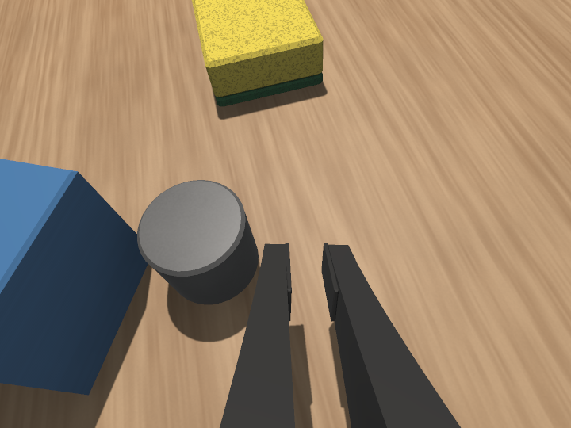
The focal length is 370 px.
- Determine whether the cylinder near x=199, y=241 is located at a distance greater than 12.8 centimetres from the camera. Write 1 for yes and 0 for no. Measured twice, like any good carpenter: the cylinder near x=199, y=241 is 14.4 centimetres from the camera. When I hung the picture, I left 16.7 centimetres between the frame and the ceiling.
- 1
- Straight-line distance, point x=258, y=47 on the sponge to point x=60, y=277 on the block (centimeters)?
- 15.9 centimetres
